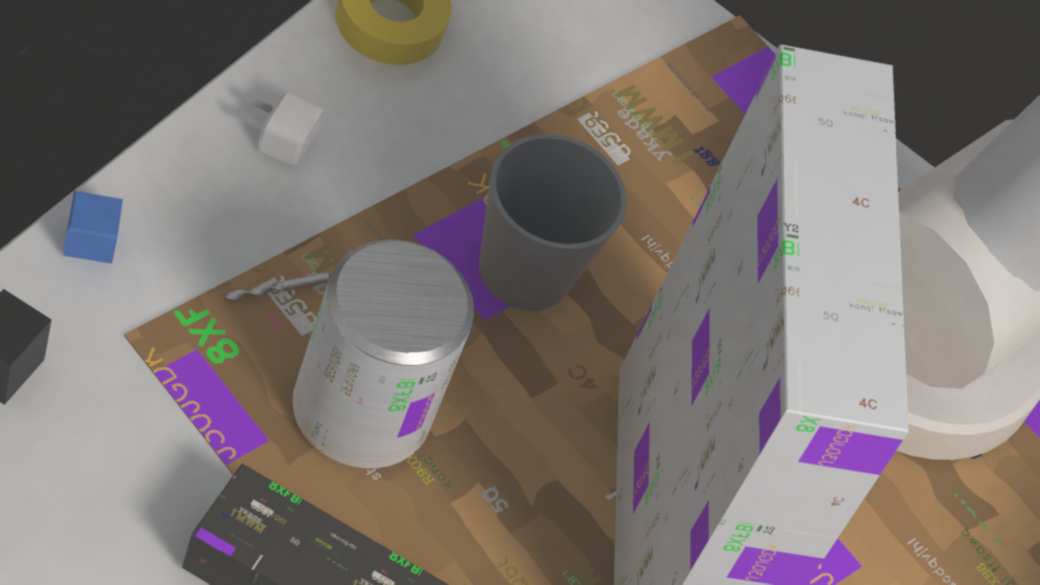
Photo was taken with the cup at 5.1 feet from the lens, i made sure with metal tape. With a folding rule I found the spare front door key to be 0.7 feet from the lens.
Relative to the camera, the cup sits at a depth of 5.1 feet.
